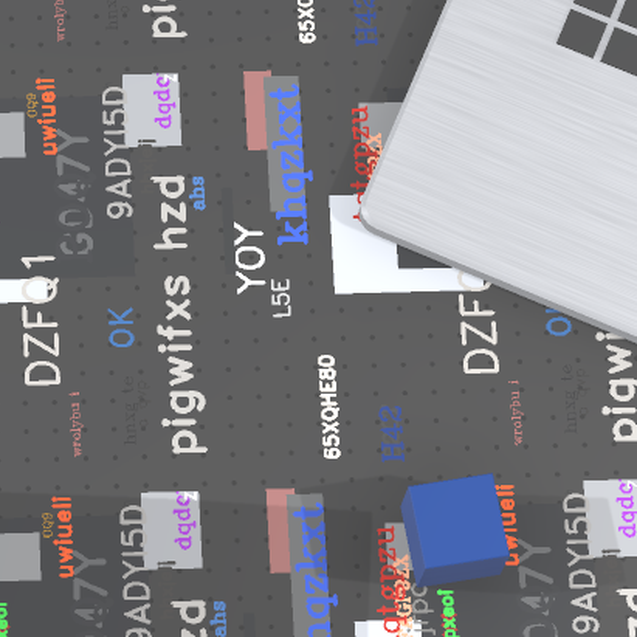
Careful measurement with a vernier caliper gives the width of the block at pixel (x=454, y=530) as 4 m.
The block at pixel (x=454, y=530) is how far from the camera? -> Around 175 centimeters.
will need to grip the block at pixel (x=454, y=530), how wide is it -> I think there's been a mix-up: it looks like 4 centimeters, not 4 m.
